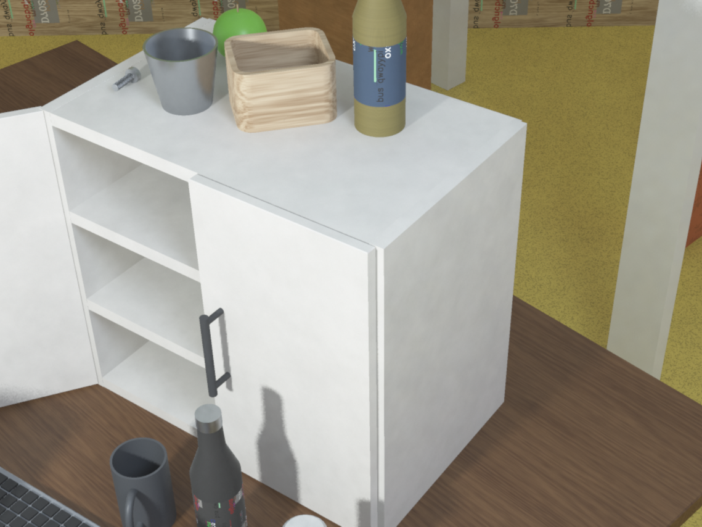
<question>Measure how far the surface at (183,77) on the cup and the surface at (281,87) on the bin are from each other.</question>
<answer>0.12 meters</answer>
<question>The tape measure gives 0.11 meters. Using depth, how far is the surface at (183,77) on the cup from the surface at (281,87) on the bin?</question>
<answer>0.11 meters</answer>
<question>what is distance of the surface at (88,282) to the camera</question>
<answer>1.49 meters</answer>
